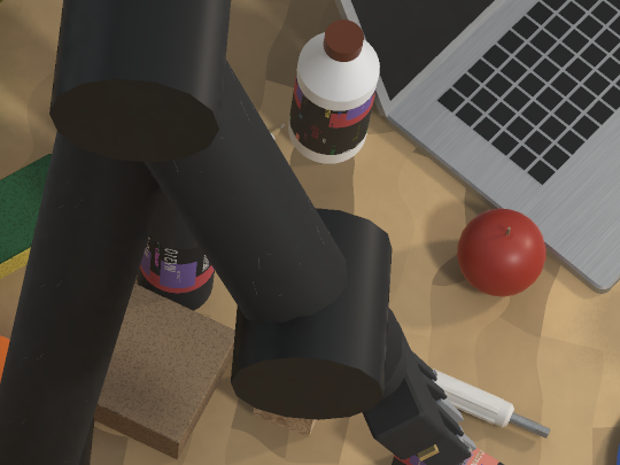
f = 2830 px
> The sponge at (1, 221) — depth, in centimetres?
approximately 218 centimeters
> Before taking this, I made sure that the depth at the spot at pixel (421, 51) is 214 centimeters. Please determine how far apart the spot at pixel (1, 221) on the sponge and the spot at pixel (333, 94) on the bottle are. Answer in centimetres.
approximately 26 centimeters
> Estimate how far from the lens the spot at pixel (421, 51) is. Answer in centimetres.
214 centimeters
